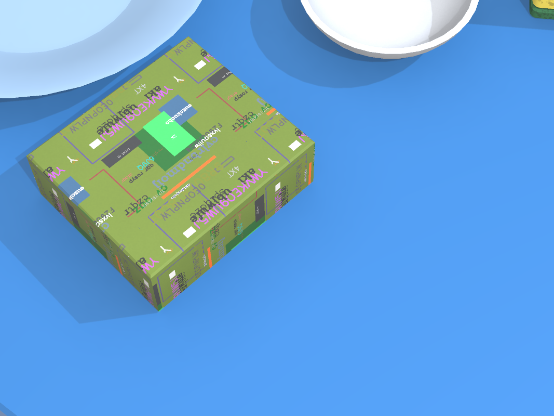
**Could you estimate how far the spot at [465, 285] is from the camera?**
0.413 m

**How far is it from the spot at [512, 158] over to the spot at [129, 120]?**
0.16 m

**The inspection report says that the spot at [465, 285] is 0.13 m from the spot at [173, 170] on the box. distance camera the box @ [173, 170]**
0.43 m

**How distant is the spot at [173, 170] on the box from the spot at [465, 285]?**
0.13 m

